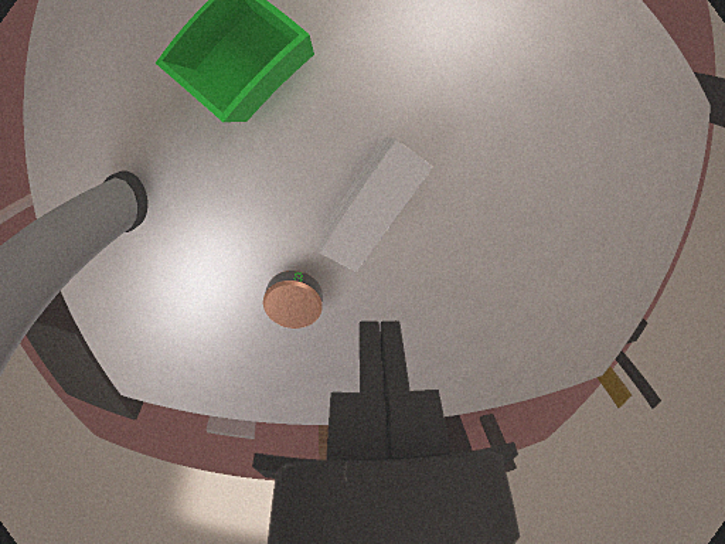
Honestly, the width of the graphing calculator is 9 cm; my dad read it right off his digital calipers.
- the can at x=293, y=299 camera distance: 36.3 cm.
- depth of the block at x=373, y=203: 28.1 cm.
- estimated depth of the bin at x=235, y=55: 22.2 cm.
